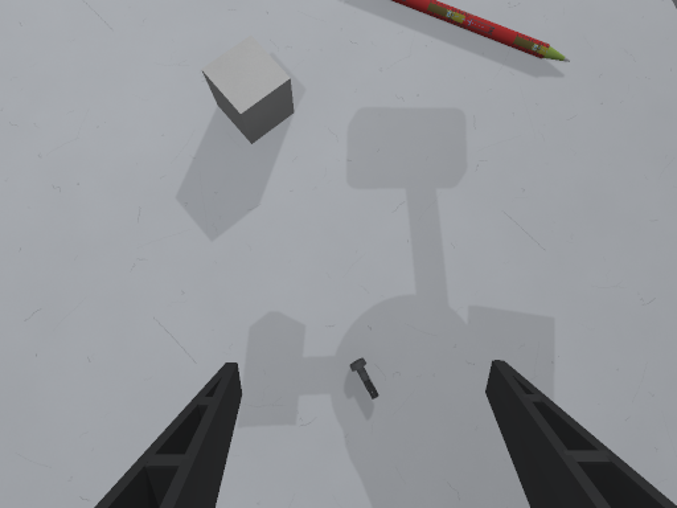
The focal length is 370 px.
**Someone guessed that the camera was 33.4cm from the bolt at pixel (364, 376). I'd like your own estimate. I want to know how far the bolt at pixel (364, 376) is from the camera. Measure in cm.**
17 cm.

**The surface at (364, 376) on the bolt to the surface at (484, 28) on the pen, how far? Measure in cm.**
19.9 cm.

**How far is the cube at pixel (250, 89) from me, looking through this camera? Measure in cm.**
16.8 cm.

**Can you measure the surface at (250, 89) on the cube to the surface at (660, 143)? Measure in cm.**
22.4 cm.

